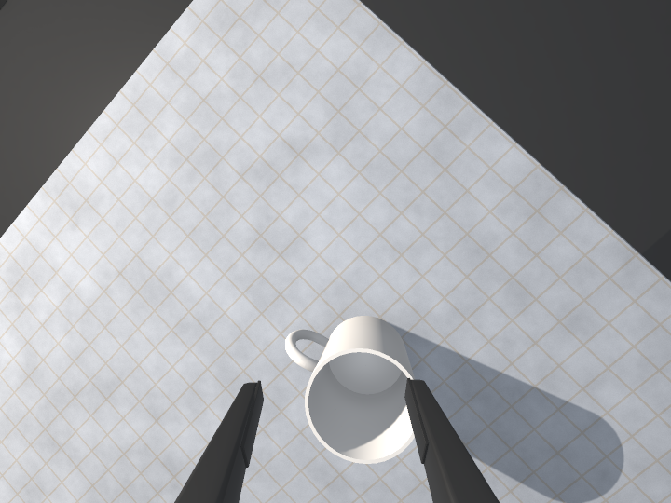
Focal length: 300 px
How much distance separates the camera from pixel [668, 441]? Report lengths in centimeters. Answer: 29.8
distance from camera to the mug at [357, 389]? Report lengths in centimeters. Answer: 33.3
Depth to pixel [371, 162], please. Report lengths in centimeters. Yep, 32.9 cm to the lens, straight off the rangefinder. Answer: 32.9
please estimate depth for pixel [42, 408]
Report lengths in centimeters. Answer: 39.2
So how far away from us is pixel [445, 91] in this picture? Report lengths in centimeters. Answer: 31.7
